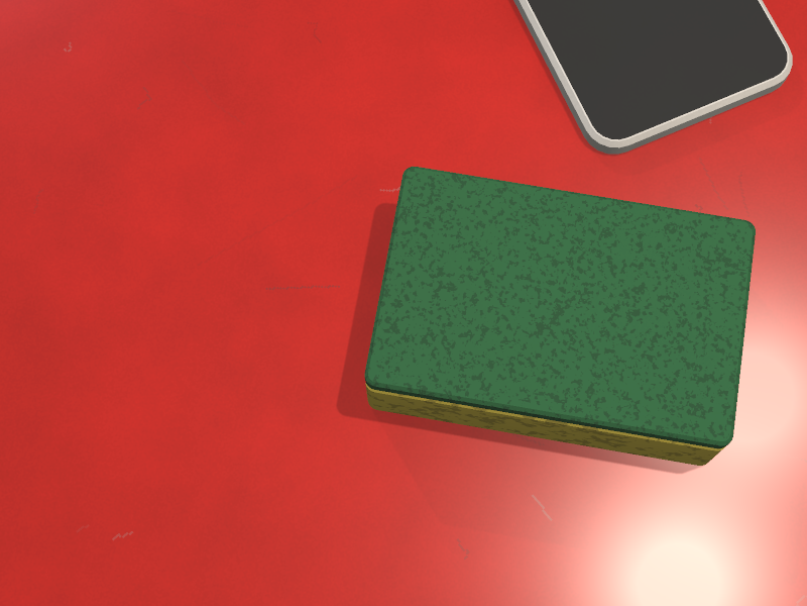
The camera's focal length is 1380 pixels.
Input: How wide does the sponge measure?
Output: 0.07 m
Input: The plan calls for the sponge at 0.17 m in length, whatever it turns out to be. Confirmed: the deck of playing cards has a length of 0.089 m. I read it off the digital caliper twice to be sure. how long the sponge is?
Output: 0.101 m
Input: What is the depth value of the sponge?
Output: 0.382 m
